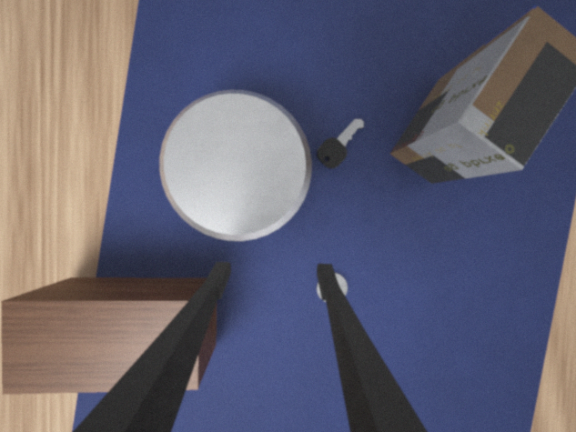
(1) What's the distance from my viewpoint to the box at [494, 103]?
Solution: 107 mm.
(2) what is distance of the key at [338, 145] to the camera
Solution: 164 mm.
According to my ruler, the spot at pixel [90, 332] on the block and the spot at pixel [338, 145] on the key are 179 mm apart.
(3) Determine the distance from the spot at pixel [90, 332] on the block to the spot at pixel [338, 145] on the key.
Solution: 179 mm.
